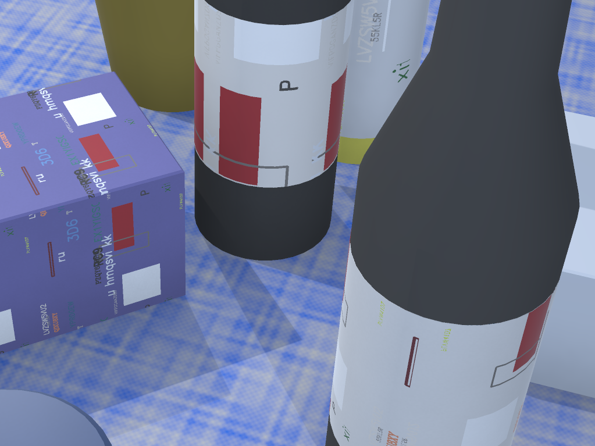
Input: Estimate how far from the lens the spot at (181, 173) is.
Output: 42.9 cm
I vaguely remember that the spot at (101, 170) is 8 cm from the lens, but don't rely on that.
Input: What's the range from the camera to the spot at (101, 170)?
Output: 42.6 cm
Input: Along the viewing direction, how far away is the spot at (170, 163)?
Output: 43.1 cm
